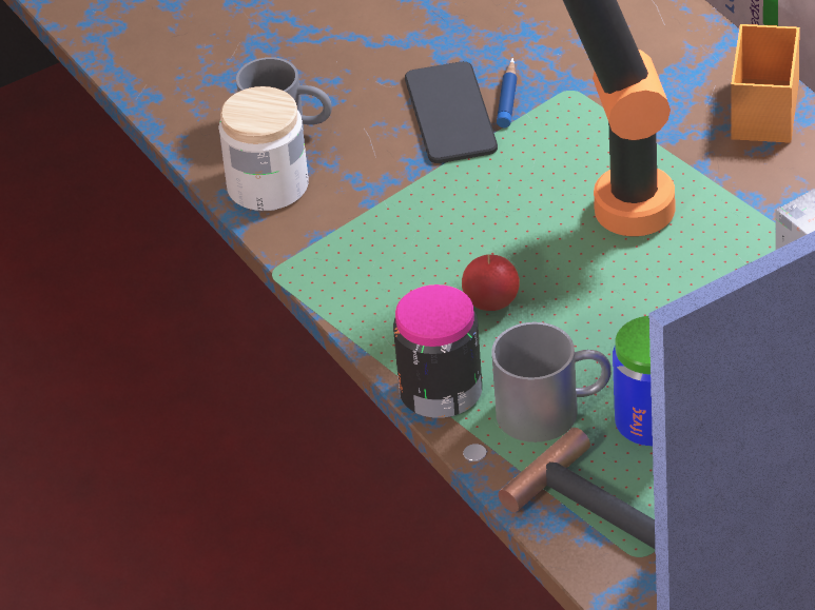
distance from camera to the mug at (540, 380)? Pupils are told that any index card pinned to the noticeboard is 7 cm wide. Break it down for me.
Physical size: about 9.8 cm
Opposite edges: (492, 357), (576, 406)
Size in the image = sqrt((576 - 492)^2 + (406 - 357)^2) = 97 px
Focal length: about 3450 px
Depth = focal length * physical size / size in the image = 3450 * 9.8 / 97 = 348.6 cm
